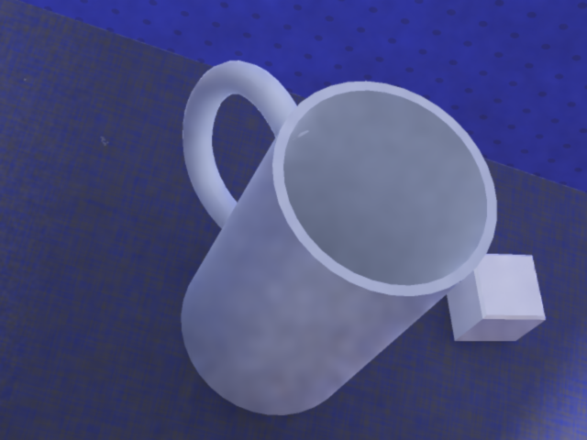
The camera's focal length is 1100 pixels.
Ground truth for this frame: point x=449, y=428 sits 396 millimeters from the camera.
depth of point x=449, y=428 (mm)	396
